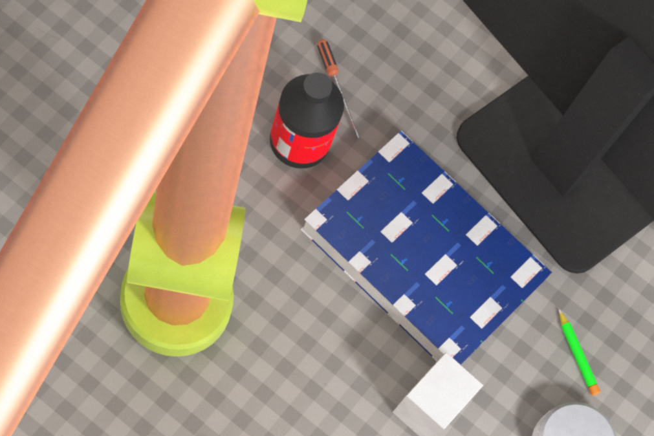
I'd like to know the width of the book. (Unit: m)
about 0.16 metres
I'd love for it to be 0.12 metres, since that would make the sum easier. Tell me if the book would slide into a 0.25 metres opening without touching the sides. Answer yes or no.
yes
